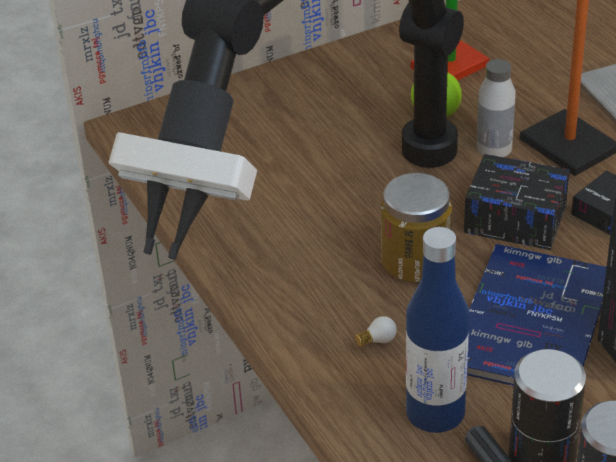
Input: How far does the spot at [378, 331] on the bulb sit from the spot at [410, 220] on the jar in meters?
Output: approximately 0.13m
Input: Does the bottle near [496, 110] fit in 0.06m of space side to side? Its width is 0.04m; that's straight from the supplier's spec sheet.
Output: yep
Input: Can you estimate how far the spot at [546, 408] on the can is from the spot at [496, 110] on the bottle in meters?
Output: approximately 0.48m
